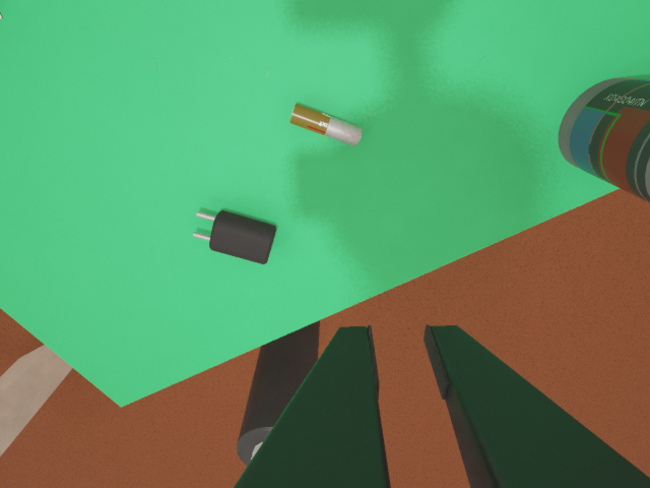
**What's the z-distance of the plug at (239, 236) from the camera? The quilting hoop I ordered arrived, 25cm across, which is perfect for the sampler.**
The camera is separated from the plug at (239, 236) by 28cm.

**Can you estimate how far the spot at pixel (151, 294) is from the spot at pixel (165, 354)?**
A string stretched from the spot at pixel (165, 354) to the spot at pixel (151, 294) would measure 8cm.

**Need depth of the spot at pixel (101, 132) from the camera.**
The z-distance from the camera to the spot at pixel (101, 132) is 27cm.

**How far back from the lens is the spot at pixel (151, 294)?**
The scene depth at the spot at pixel (151, 294) is 34cm.

